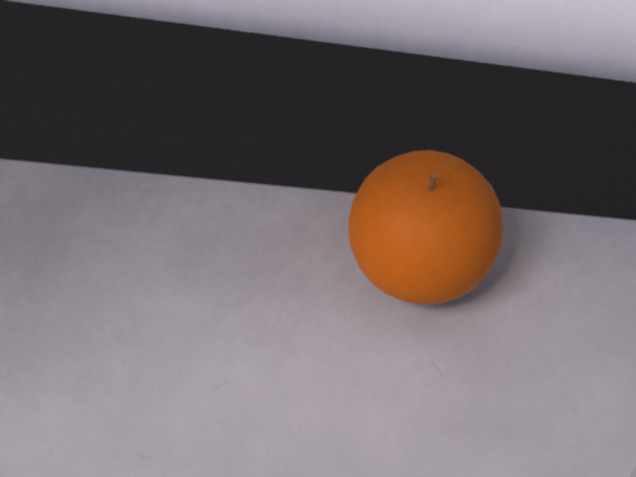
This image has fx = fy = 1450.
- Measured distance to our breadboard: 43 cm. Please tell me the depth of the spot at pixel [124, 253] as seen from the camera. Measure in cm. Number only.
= 63.6
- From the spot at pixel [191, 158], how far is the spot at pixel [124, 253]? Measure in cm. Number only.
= 99
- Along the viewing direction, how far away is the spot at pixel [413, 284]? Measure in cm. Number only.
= 58.8
